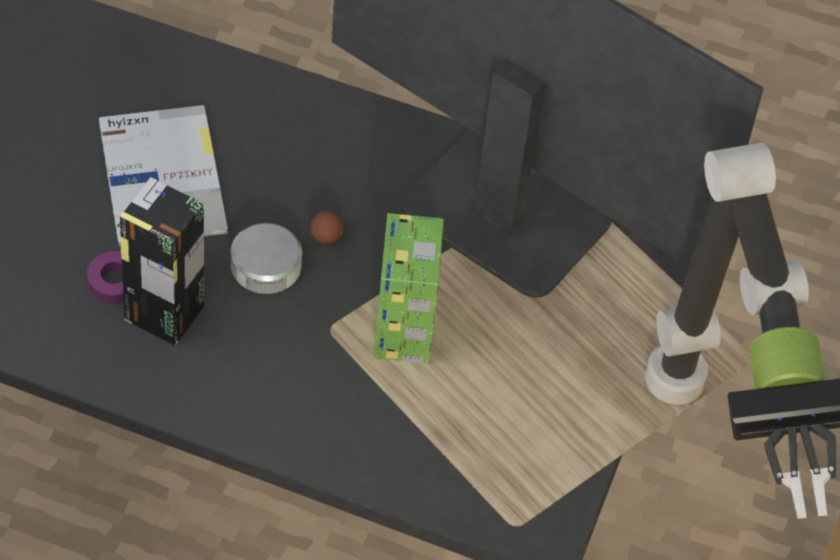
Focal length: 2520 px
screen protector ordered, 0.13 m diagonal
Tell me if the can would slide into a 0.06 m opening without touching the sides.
no
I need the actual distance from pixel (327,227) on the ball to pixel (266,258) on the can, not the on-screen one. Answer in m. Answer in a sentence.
The segment joining pixel (327,227) on the ball and pixel (266,258) on the can has a length of 0.09 m.
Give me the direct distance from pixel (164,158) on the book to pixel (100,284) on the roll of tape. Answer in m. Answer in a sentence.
The distance from pixel (164,158) on the book to pixel (100,284) on the roll of tape is 0.21 m.
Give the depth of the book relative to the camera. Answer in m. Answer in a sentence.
The camera sees the book at a depth of 3.12 m.
